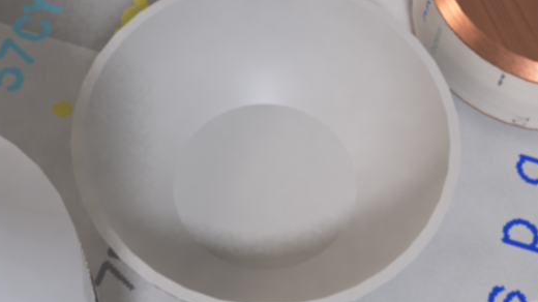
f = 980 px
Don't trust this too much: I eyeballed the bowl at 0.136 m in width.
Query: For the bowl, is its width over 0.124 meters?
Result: no
